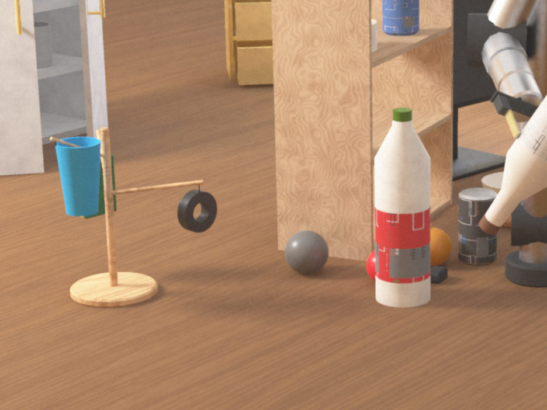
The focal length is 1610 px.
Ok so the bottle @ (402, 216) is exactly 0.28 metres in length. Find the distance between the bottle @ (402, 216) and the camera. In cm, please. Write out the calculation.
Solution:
True size = 28.0 cm (given)
Endpoints: (402, 107), (402, 306)
Size in the image = 306 - 107 = 199 px
Depth = focal length * true size / size in the image = 1610 * 28.0 / 199 = 226.5 cm
